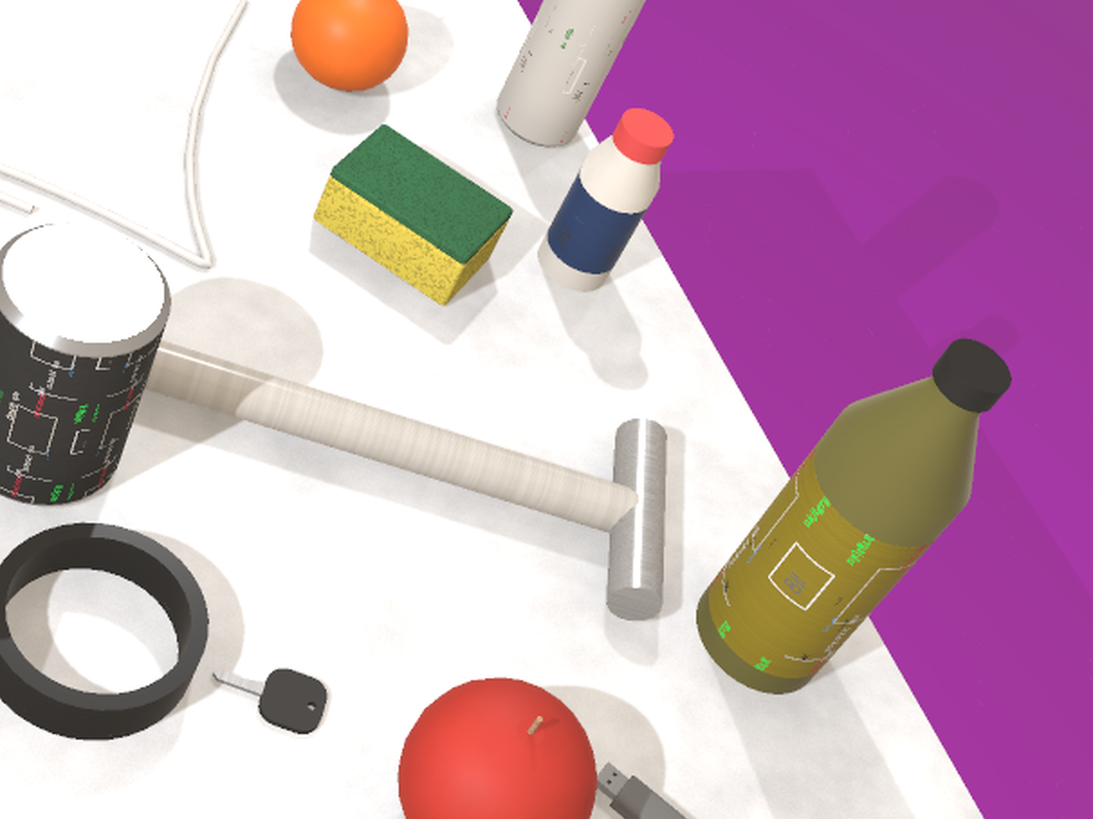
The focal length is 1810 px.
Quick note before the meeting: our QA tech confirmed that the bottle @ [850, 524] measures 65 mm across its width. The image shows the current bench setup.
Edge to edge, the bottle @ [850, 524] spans 65 mm.
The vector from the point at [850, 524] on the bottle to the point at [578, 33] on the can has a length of 369 mm.
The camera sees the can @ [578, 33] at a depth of 1029 mm.
